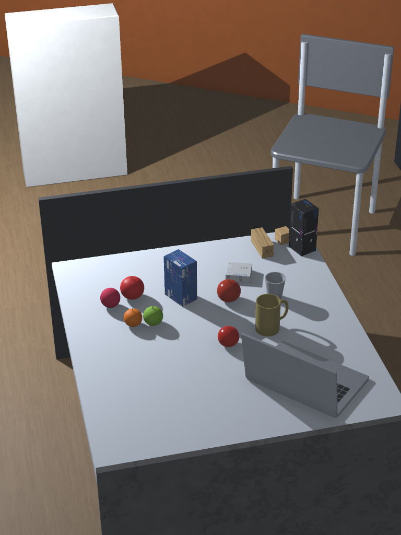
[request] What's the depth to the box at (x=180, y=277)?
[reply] 11.4ft.
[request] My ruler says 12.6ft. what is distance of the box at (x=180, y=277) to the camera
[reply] 12.6ft.
